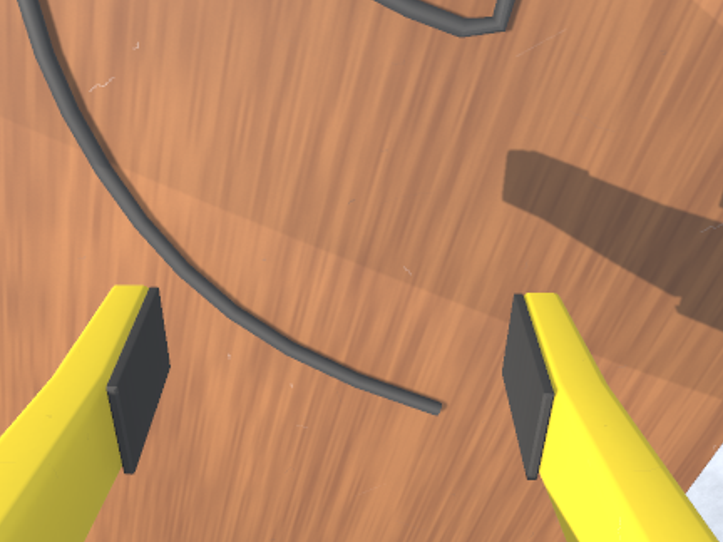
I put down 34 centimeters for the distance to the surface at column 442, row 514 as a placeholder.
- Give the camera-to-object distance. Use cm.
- 33.8 centimeters
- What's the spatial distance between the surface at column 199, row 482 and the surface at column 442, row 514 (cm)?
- 10.8 centimeters
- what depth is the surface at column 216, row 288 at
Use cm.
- 26.6 centimeters
